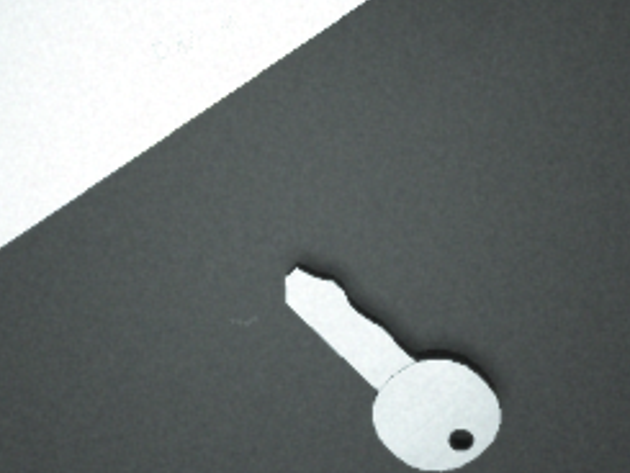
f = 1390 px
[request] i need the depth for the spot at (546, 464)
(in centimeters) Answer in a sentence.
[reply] It's roughly 21 cm from the lens.
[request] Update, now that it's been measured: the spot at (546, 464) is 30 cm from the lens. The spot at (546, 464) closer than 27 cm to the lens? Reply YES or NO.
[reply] NO
